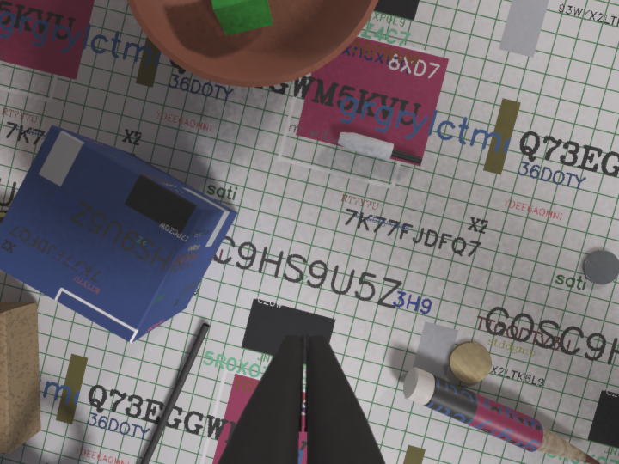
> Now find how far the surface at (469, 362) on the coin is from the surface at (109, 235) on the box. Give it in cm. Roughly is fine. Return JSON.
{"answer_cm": 20}
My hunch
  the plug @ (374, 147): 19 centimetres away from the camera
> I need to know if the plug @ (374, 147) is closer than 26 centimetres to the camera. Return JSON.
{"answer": true}
